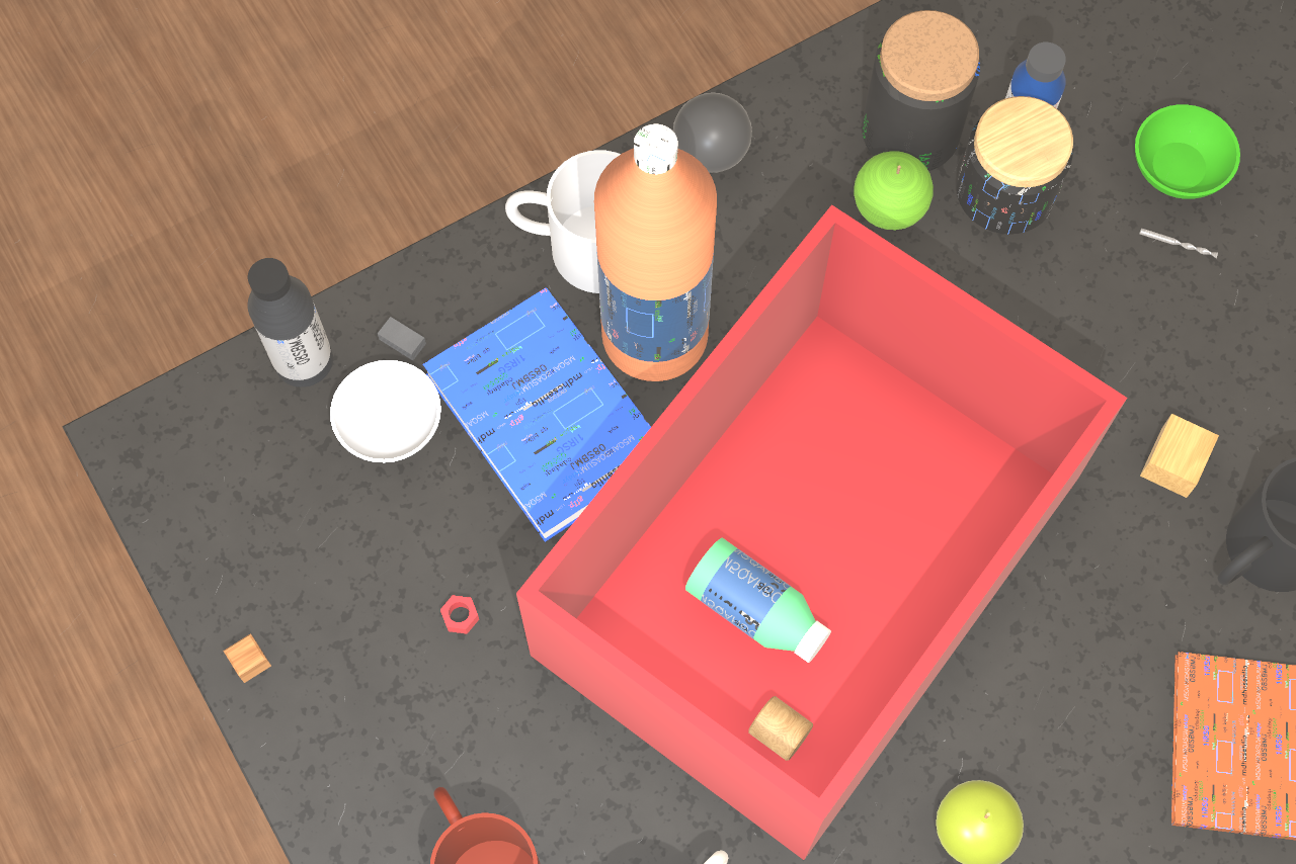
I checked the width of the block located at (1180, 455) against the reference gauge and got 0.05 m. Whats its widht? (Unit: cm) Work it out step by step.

True span = 5.0 cm (your figure)
There's nothing to calculate: the width is 5.0 cm.
